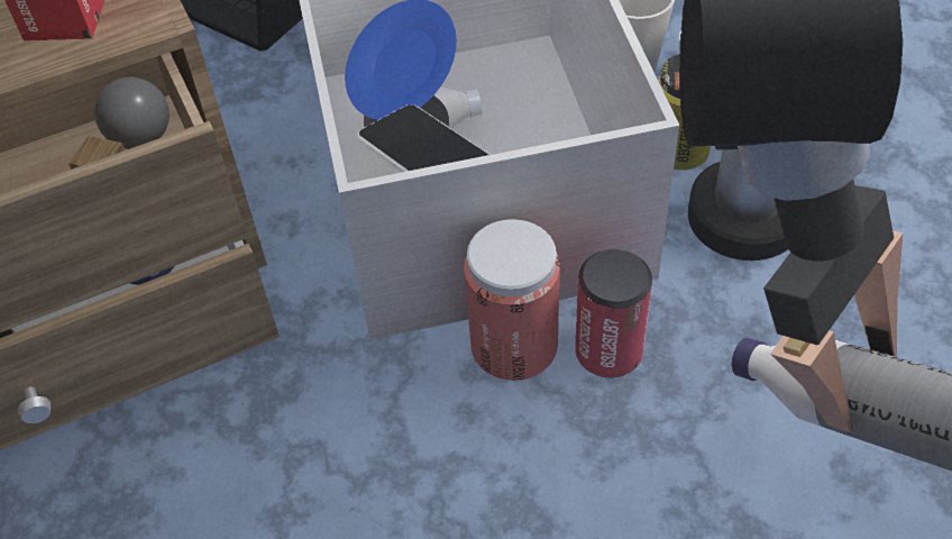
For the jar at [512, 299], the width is 8.1 cm.
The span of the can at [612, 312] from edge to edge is 6.2 cm.
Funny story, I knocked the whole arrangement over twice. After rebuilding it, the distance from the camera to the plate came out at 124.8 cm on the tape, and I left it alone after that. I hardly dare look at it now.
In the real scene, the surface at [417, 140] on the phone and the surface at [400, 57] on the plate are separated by 15.3 cm, point to point.
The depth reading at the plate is 124.8 cm.
